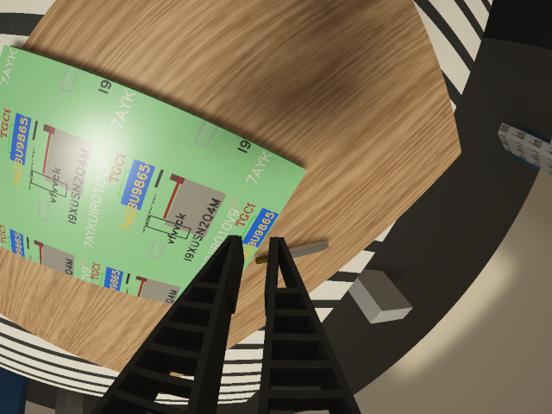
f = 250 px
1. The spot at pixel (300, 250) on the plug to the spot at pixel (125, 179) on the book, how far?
About 15.7 centimeters
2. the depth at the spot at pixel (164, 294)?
About 20.3 centimeters
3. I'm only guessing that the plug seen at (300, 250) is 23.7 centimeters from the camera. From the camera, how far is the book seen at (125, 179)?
About 14.5 centimeters
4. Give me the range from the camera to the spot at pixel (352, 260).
About 27.2 centimeters
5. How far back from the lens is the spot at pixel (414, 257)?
About 185.2 centimeters
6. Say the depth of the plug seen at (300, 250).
About 22.5 centimeters
